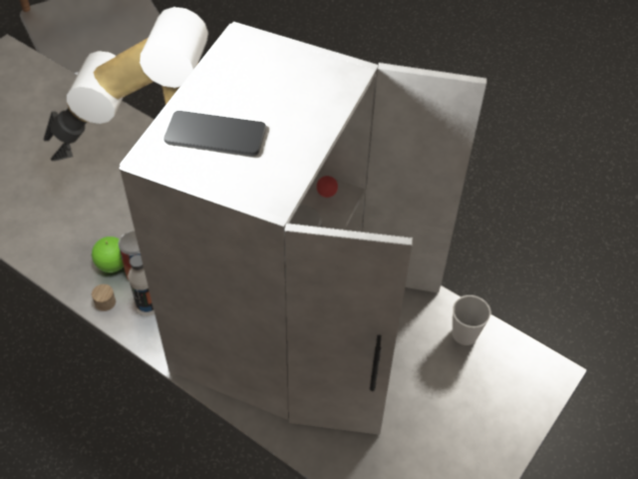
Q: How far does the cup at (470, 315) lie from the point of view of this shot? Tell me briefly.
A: The distance from the camera to the cup at (470, 315) is 1.89 m.
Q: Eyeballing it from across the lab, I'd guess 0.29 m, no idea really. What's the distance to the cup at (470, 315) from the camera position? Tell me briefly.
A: The cup at (470, 315) is at a depth of 1.89 m.
